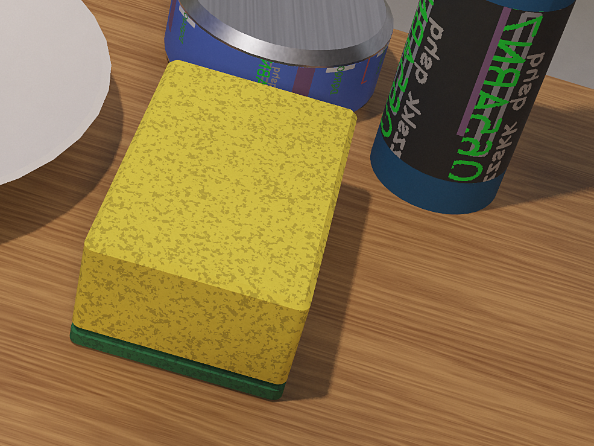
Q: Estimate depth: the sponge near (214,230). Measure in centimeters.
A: Roughly 39.1 cm
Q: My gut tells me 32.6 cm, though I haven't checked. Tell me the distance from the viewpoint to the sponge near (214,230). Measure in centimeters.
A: Roughly 39.1 cm
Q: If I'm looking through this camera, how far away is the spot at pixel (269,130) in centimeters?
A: Roughly 43.3 cm
